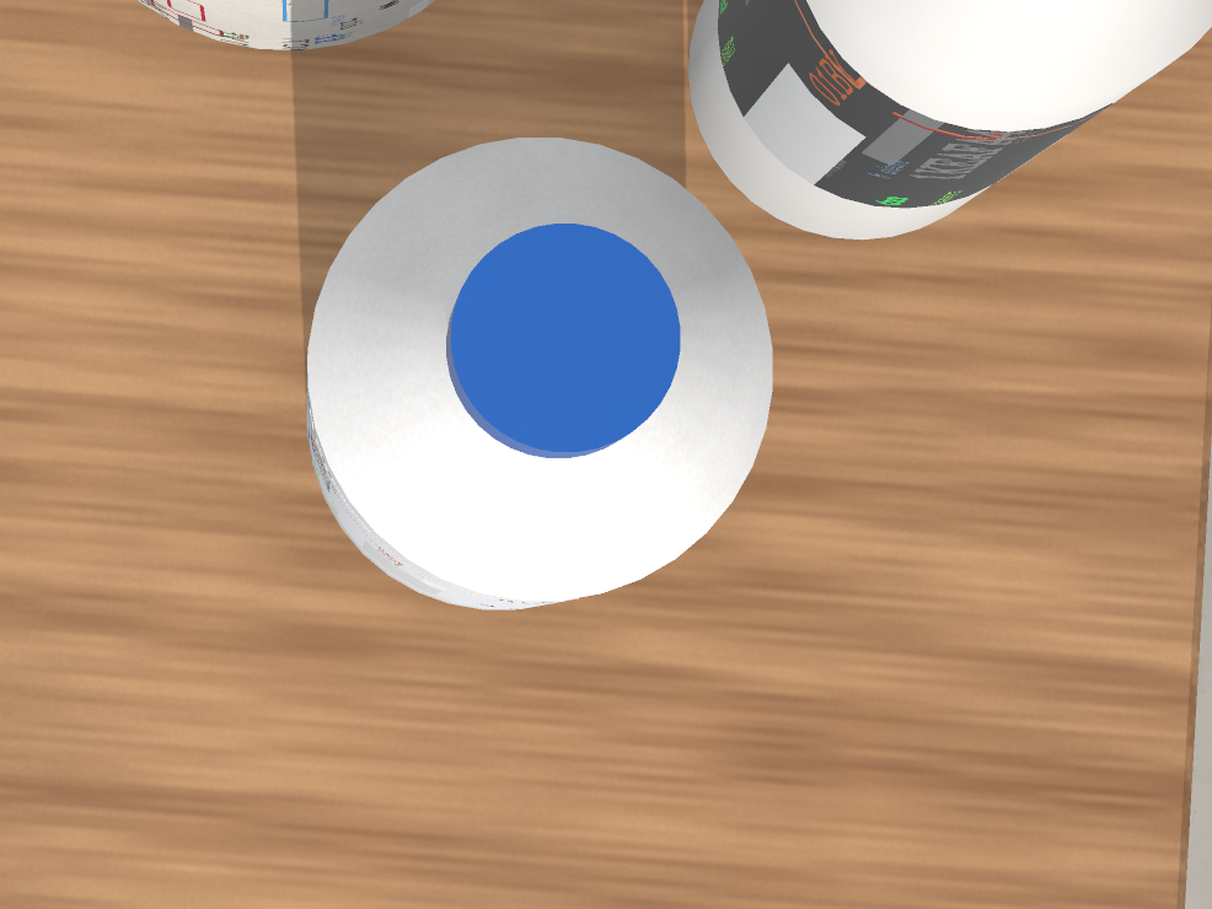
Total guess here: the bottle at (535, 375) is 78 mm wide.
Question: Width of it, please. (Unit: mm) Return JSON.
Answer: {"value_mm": 66}

